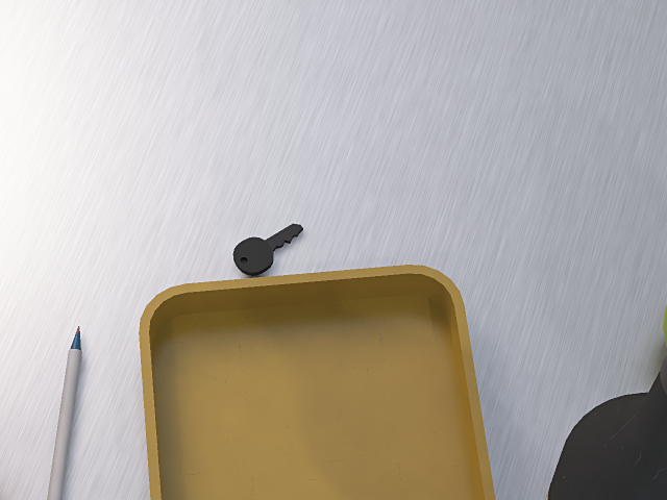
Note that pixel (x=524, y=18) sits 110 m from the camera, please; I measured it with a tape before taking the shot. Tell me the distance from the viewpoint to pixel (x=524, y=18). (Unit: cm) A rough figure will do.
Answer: About 109 centimetres, going by the photo. Is 110 m a typo?
